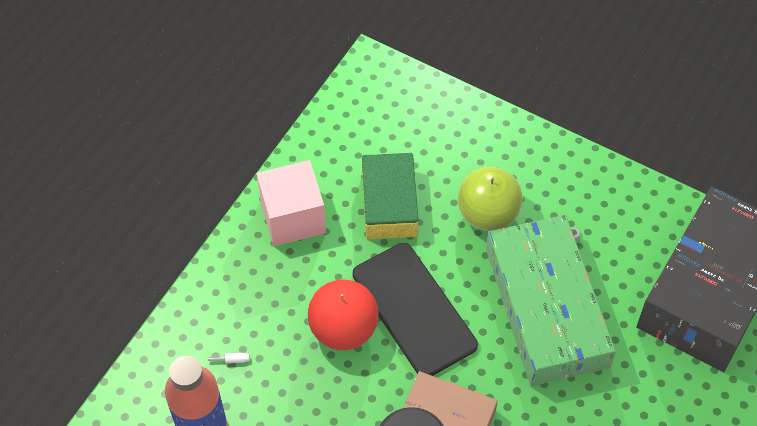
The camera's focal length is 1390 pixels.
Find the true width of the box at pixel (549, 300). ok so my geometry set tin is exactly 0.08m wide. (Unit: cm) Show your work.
Depth ≈ 144.6 cm
Edges: (506, 313), (592, 285)
Apparent size = √((592 − 506)² + (313 − 285)²) = 90 px
True size = depth × apparent size ÷ focal length = 144.6 × 90 ÷ 1390 = 9.4 cm
